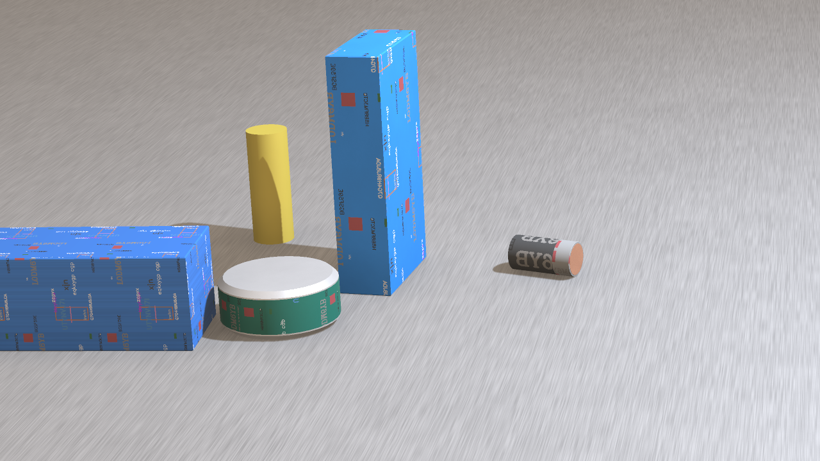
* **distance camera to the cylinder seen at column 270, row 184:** 1.55 metres
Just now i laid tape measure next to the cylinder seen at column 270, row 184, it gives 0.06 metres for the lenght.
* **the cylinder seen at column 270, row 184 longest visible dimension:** 0.06 metres
